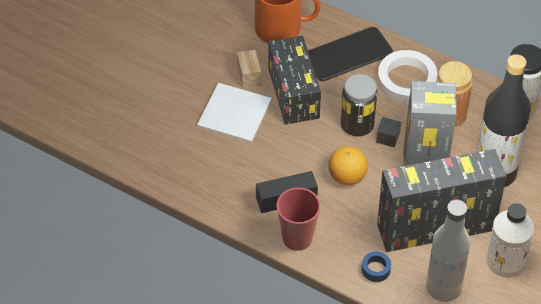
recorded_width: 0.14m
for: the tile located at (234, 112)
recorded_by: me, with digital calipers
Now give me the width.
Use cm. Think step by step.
True size ~ 14.0 cm (as stated)
So the width is 14.0 cm.
